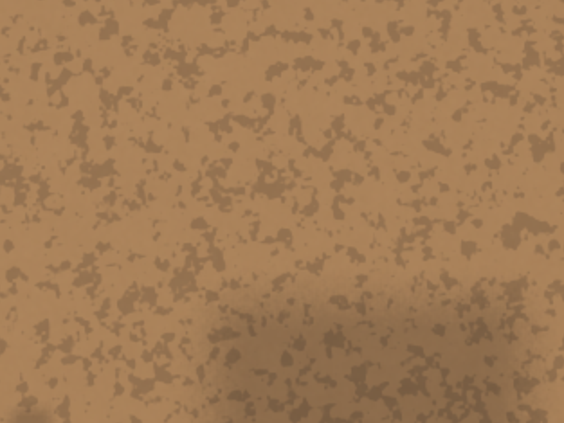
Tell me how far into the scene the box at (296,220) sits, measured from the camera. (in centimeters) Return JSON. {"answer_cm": 17.7}
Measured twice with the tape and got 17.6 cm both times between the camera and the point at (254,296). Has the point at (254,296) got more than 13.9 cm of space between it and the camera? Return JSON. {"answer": true}
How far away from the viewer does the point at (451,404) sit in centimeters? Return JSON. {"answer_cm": 16.6}
